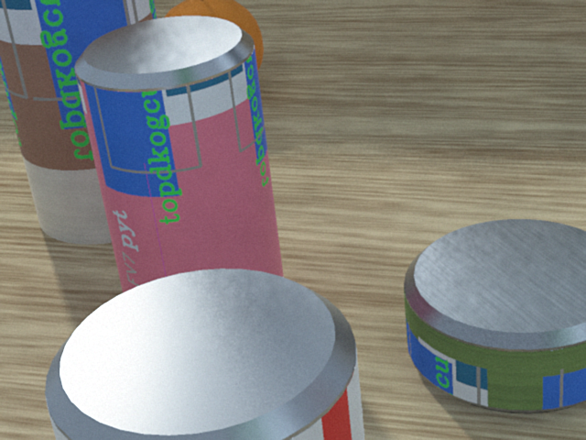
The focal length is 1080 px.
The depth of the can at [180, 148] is 37.6 cm.
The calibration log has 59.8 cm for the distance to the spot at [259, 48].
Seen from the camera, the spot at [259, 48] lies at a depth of 59.8 cm.
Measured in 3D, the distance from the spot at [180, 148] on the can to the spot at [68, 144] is 12.3 cm.
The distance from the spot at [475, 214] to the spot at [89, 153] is 17 cm.
